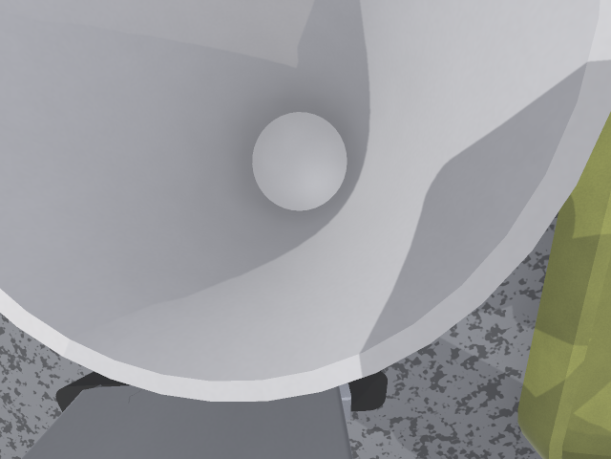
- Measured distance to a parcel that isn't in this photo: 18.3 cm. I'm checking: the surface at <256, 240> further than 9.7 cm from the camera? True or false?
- False.
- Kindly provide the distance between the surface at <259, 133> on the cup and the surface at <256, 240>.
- 6.9 cm.
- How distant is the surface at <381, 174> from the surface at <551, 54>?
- 4.4 cm.
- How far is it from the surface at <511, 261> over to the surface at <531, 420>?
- 18.3 cm.
